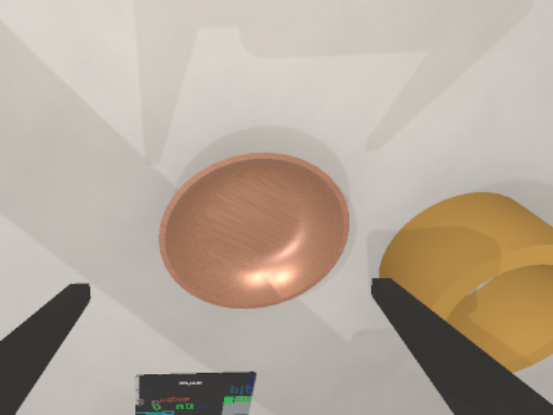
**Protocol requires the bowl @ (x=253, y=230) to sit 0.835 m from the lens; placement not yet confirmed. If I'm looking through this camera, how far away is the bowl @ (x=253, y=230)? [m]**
0.212 m

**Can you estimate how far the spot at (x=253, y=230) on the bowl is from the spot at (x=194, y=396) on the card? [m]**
0.154 m

